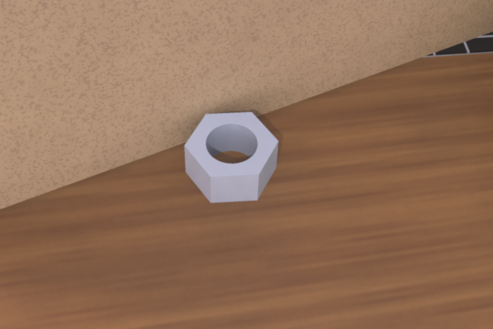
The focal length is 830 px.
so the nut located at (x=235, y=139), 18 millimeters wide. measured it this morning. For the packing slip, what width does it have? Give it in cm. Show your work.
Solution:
Actual size: about 1.8 cm (given)
There's nothing to calculate: the width is 1.8 cm.
